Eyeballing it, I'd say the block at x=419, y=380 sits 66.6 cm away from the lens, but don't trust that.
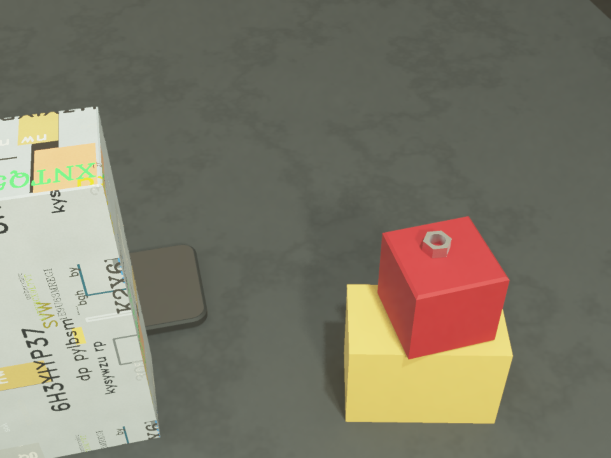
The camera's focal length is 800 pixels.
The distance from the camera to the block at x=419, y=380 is 43.8 cm.
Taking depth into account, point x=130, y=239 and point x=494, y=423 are 28.3 cm apart.
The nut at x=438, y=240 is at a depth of 41.2 cm.
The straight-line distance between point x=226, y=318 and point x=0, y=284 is 19.2 cm.
